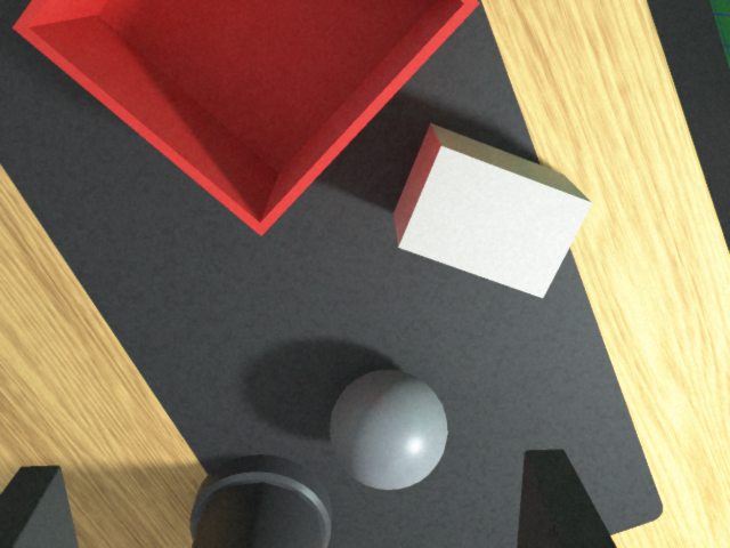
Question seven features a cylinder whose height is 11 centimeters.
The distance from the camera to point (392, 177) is 38.2 centimeters.
